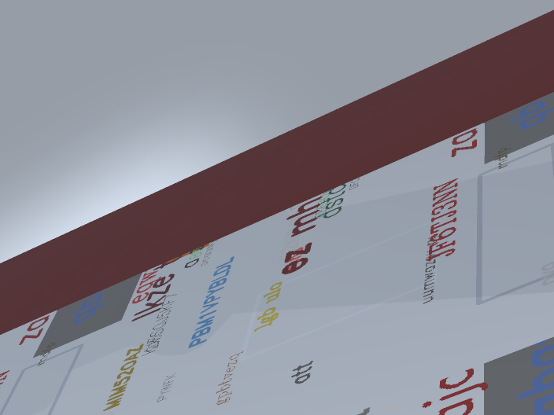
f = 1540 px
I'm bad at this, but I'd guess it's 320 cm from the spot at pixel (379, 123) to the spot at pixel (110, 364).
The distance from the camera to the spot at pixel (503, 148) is 101 cm.
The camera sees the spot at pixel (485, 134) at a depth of 105 cm.
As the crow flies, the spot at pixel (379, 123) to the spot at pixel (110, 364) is 333 cm.
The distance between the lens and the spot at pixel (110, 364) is 102 cm.
